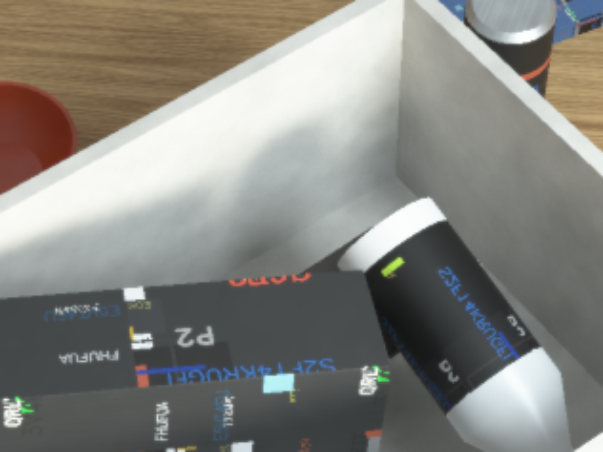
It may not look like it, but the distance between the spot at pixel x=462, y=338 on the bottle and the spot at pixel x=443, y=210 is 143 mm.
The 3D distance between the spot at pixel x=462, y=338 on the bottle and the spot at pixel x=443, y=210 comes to 143 mm.
